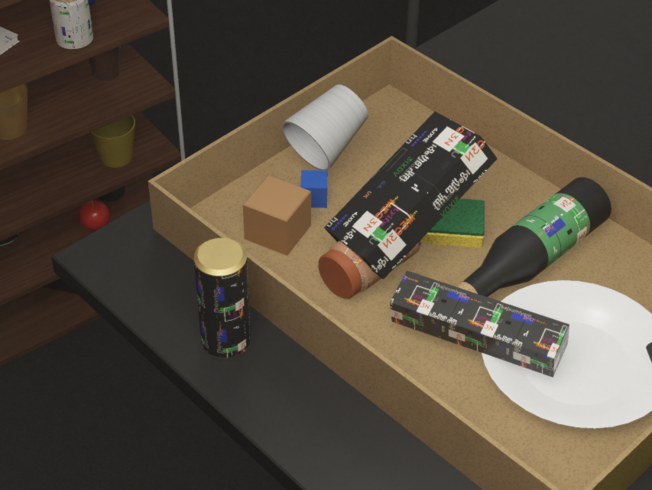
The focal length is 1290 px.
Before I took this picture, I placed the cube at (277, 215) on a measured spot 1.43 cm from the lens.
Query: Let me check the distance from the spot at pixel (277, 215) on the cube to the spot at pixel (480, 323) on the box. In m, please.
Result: 0.27 m
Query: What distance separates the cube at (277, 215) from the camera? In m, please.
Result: It looks closer to 1.43 m, so I'd double-check that 1.43 cm.
